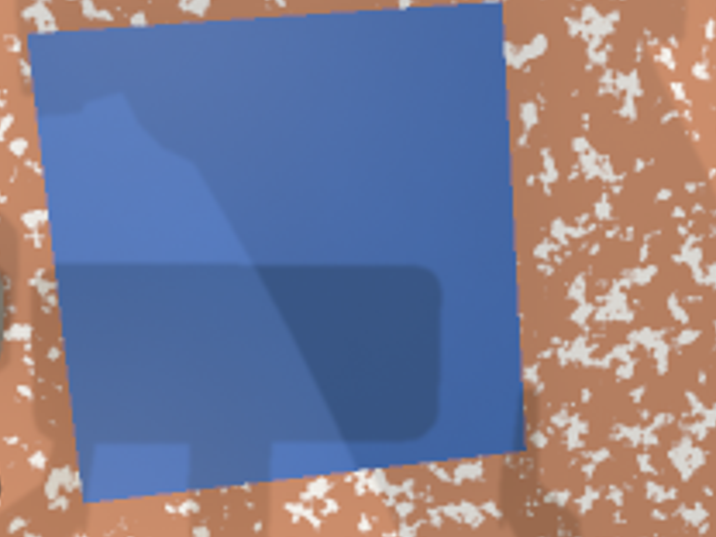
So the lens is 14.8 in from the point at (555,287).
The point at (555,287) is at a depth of 14.8 in.
